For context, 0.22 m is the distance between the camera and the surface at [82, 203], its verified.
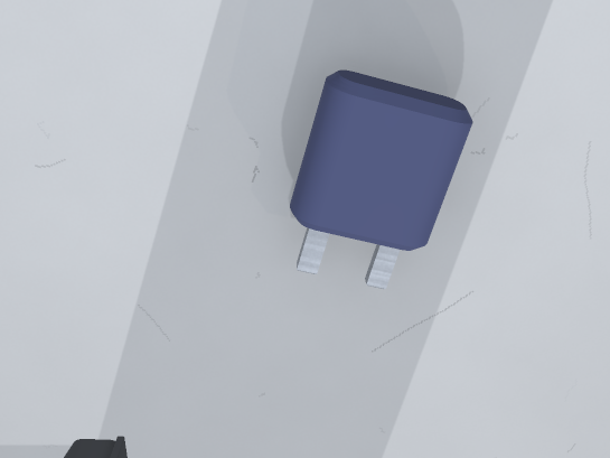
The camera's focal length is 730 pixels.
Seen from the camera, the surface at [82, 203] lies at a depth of 0.22 m.
